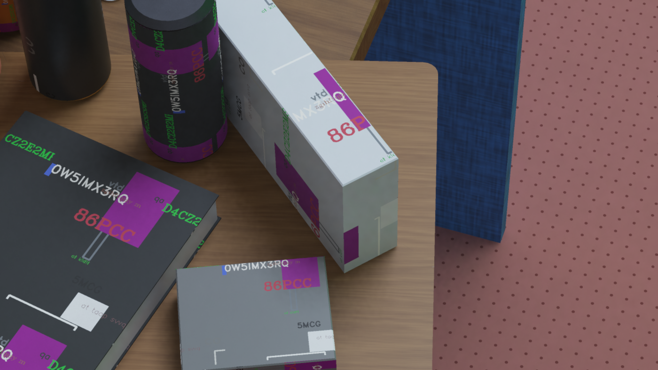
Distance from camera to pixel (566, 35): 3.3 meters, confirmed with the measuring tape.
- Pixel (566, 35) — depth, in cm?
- 330 centimeters.
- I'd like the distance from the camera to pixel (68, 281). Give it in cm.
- About 163.8 centimeters.
